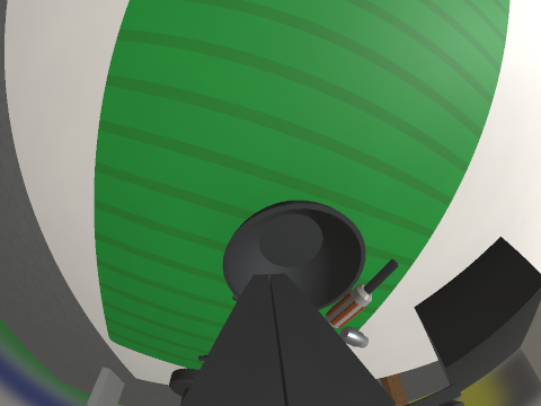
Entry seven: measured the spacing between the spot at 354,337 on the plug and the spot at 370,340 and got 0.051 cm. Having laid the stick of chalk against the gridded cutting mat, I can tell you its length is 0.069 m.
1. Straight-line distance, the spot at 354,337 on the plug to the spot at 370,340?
Roughly 0.051 m. The 0.051 cm figure must have the wrong number or unit.
